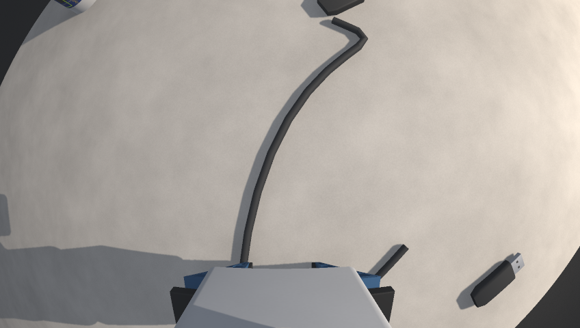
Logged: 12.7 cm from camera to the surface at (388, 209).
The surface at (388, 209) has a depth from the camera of 12.7 cm.
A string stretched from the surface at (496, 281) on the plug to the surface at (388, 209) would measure 8.6 cm.
